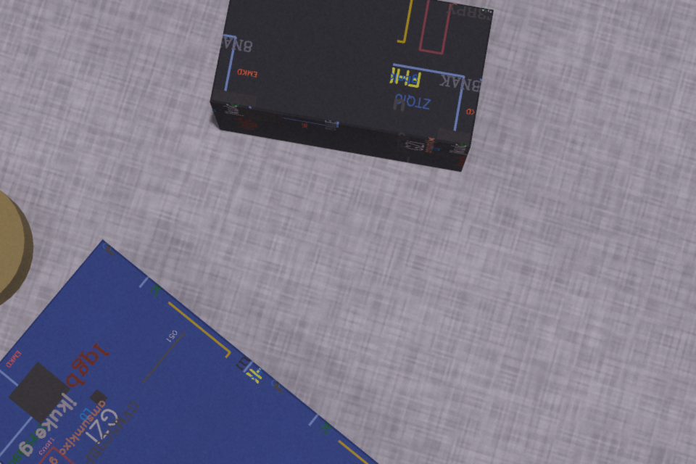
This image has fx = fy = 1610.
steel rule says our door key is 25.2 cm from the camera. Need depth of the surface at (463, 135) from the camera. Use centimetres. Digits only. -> 61.3
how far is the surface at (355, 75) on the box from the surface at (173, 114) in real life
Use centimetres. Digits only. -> 9.2
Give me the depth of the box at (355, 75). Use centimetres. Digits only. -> 61.6
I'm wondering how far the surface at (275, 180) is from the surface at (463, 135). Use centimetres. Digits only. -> 9.1
